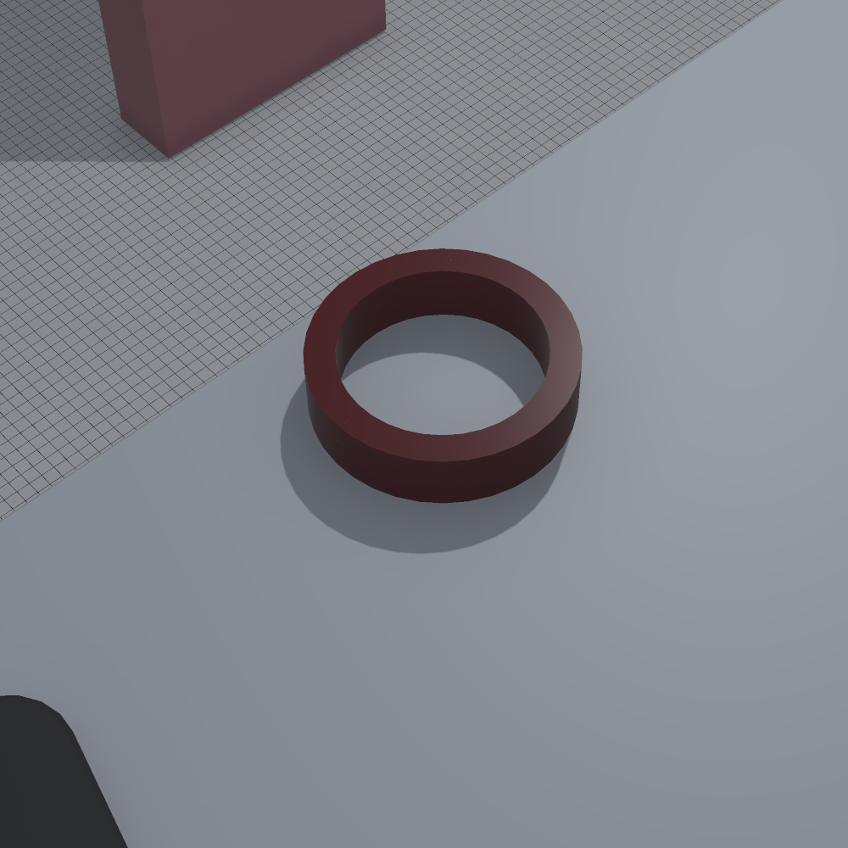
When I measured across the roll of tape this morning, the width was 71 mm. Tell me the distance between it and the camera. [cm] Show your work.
Physical span = 7.1 cm (as stated)
Edge pixels: (306, 386), (581, 364)
Span in pixels = √((581 − 306)² + (386 − 364)²) = 276 px
Focal length ≈ 1800 px
Distance from the camera = focal length × physical span / span in pixels = 1800 × 7.1 / 276 = 46.3 cm
